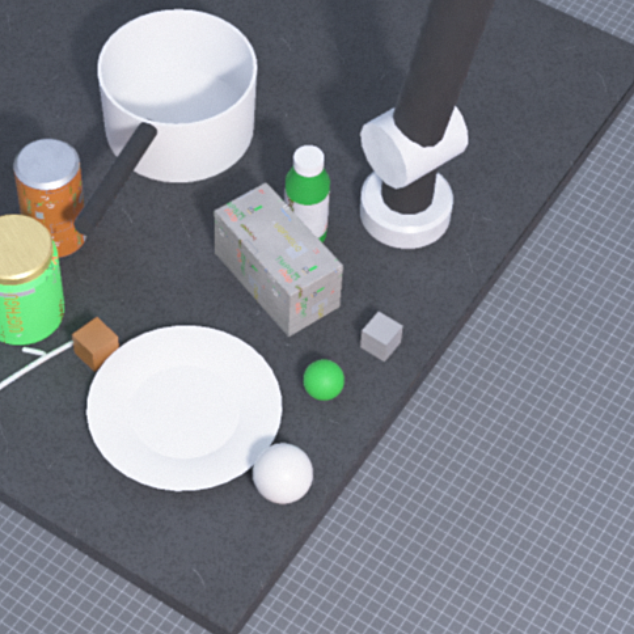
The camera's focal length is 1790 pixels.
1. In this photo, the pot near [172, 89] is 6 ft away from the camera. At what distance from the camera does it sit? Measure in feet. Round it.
6 ft
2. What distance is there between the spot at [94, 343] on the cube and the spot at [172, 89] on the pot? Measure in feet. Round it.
1 ft
